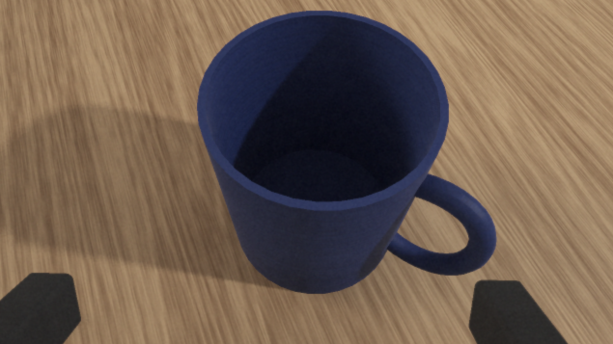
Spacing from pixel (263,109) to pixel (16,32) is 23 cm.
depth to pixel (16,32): 32.2 cm
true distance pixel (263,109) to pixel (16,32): 23 cm
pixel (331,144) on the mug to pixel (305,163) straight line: 2 cm
